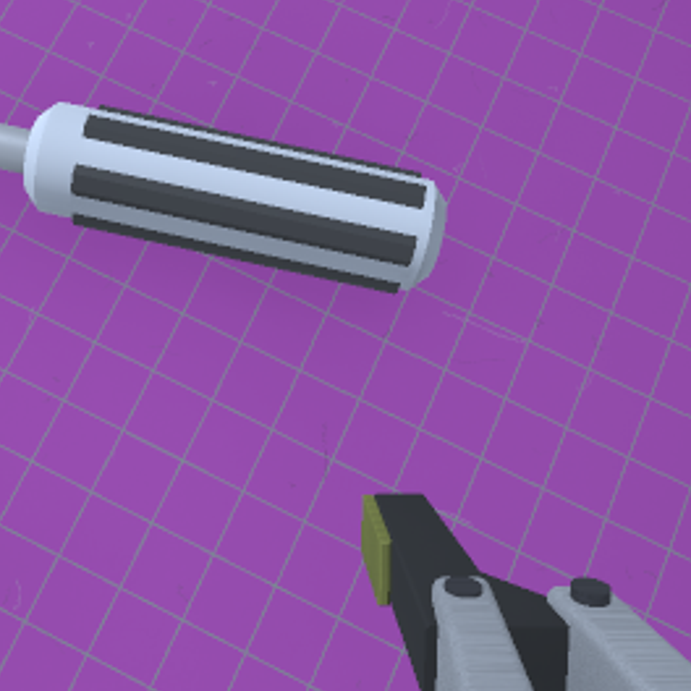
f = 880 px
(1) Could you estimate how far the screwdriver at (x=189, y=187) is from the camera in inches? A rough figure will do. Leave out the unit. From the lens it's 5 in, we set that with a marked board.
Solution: 5
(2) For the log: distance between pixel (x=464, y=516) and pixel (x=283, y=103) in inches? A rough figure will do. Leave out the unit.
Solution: 3
